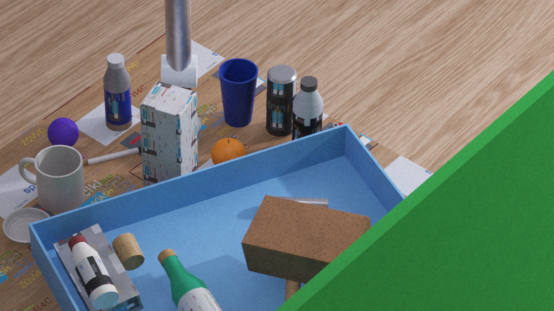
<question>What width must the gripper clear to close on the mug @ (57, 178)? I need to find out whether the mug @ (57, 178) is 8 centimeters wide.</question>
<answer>roughly 9 centimeters</answer>
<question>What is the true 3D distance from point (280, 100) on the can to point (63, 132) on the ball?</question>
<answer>roughly 39 centimeters</answer>
